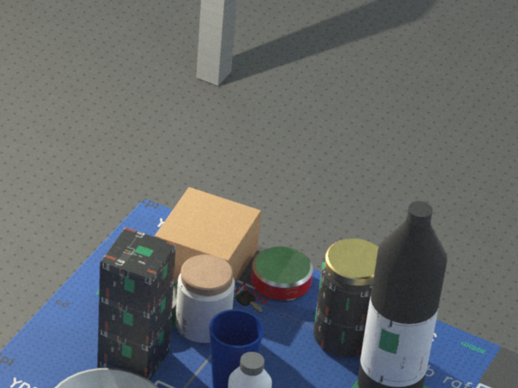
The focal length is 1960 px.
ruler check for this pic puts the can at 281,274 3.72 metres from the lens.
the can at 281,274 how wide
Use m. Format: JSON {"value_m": 0.12}
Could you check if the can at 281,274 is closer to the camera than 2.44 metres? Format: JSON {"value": false}
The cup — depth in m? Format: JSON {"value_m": 3.54}
